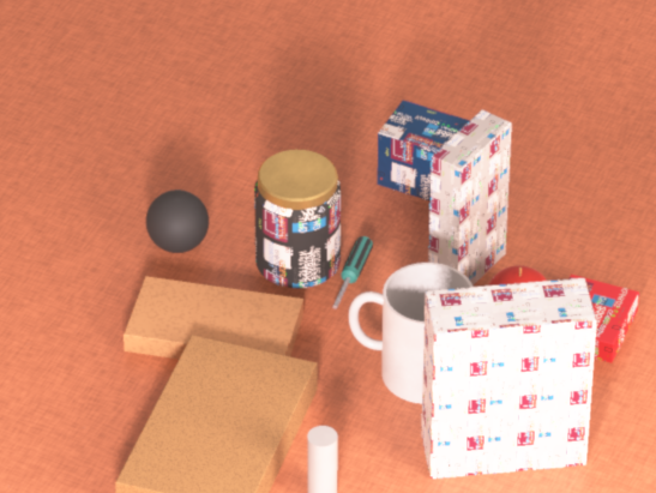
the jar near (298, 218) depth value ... 3.57 metres.
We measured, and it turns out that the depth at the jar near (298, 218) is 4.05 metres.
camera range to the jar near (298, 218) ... 4.05 metres.
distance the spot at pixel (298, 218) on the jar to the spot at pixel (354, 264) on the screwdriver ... 0.12 metres.
